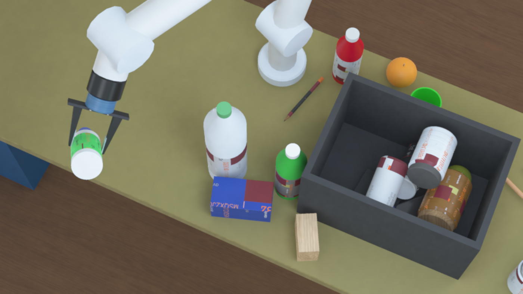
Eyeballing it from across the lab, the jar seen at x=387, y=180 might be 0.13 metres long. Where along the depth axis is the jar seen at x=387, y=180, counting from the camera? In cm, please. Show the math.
Real size: about 9.7 cm
Endpoints: (379, 201), (396, 158)
Size in the image = sqrt((396 - 379)^2 + (201 - 158)^2) = 46 px
Focal length: about 970 px
Depth = focal length * real size / size in the image = 970 * 9.7 / 46 = 204.5 cm
